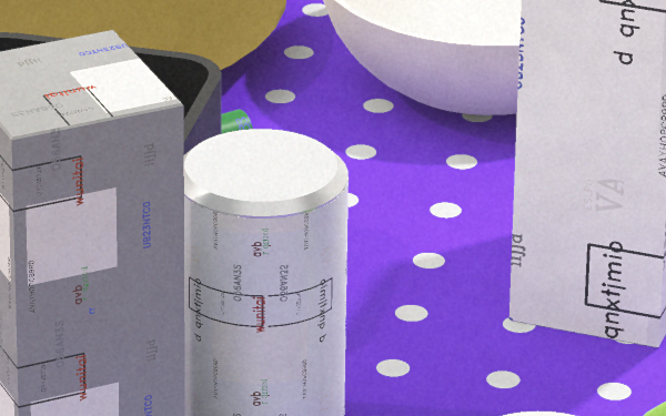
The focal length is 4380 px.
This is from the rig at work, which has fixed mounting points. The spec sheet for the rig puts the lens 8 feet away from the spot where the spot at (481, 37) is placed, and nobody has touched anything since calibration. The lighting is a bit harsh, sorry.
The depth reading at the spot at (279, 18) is 8 feet.
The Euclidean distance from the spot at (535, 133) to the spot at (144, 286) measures 1 foot.
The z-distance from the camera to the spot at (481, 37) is 8 feet.
